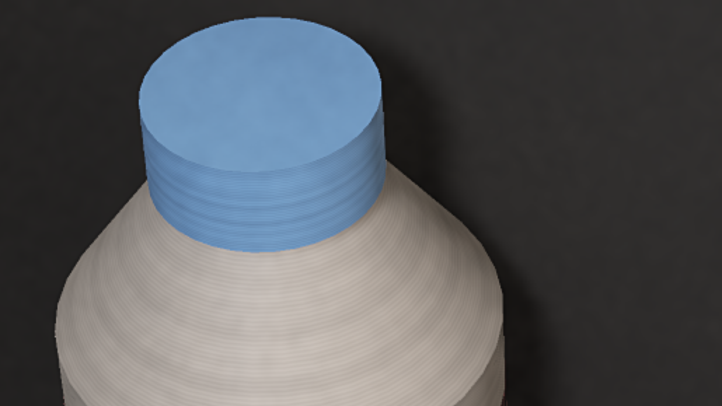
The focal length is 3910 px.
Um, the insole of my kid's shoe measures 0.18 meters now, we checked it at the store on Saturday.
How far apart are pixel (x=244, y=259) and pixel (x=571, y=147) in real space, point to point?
0.05 meters.
